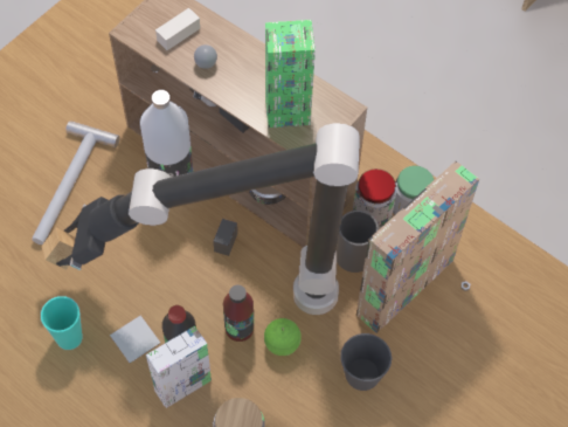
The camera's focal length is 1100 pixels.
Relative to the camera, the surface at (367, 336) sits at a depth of 1.99 m.
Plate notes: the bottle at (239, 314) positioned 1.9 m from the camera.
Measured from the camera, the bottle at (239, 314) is 1.9 m away.
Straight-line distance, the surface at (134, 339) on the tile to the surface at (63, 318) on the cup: 0.13 m.
